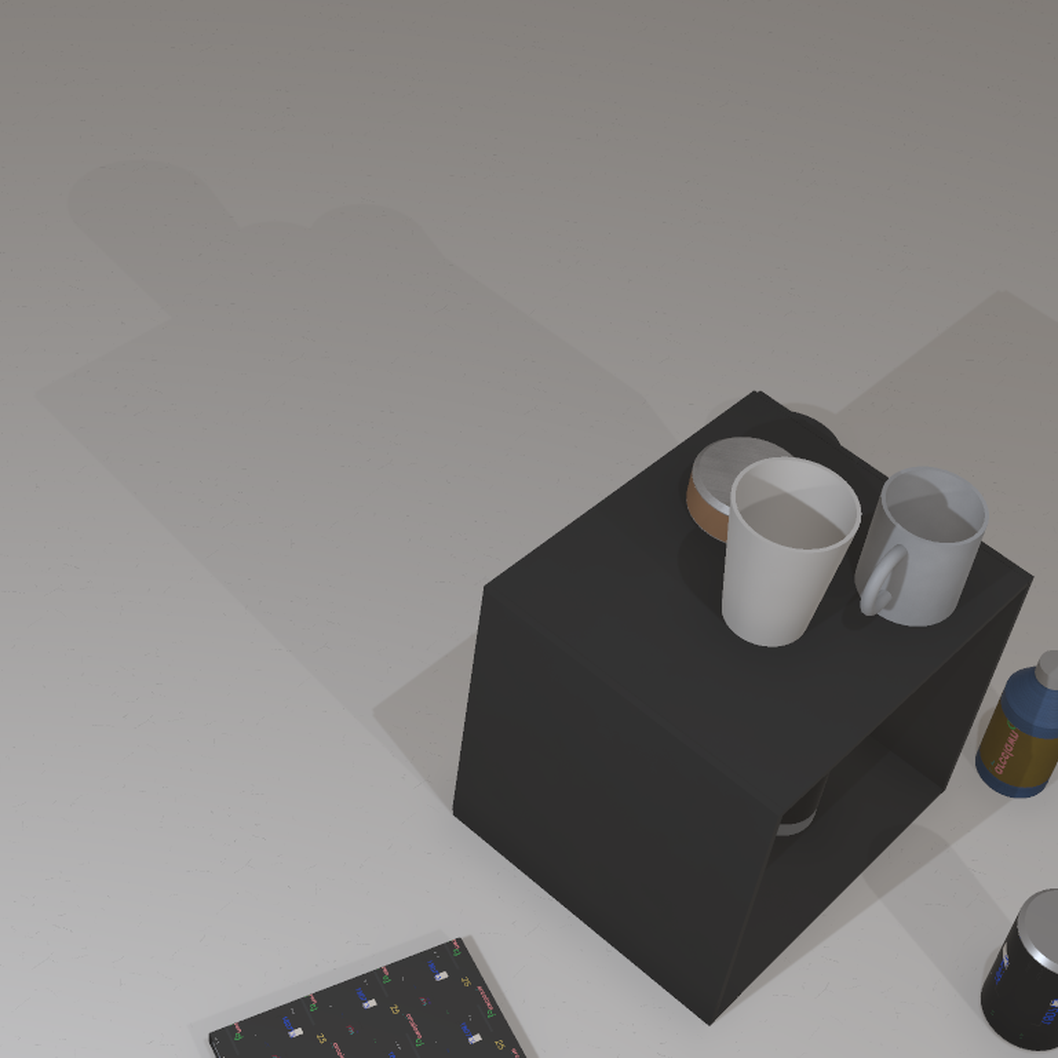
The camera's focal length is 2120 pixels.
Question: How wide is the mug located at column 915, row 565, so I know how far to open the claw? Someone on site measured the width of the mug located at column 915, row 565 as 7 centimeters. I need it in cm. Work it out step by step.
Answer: Real size = 7.0 cm (your figure)
There's nothing to calculate: the width is 7.0 cm.
